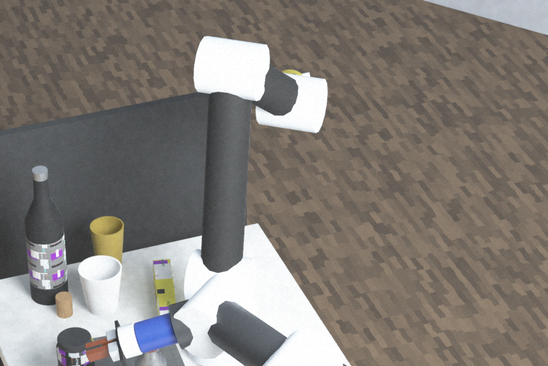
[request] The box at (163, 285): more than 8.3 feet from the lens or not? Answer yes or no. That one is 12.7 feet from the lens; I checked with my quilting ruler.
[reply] Yes.
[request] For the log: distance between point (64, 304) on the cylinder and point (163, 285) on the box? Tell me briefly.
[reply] Straight line: 0.7 feet.
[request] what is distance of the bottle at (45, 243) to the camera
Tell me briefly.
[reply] Depth: 12.5 feet.
